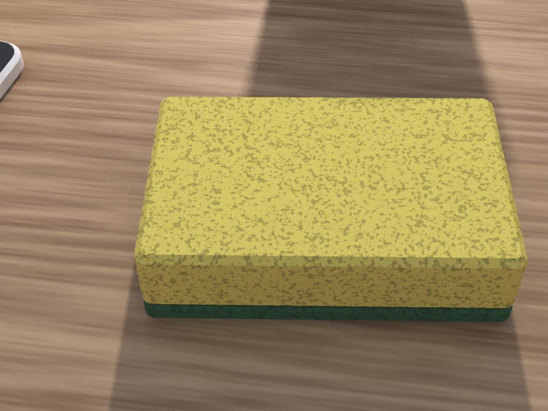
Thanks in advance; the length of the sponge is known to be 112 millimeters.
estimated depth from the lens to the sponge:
254 millimeters.
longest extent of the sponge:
112 millimeters.
